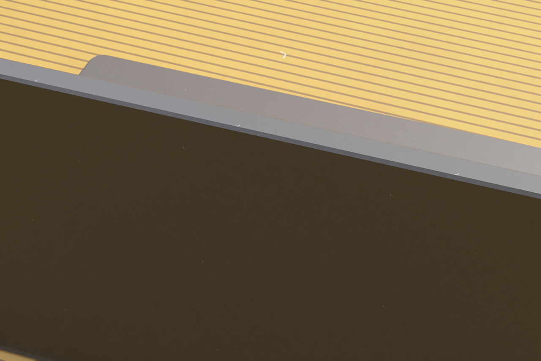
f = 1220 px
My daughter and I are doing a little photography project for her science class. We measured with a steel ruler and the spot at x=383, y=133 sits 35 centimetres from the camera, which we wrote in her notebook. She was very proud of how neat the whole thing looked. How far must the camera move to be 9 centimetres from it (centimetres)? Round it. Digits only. 26
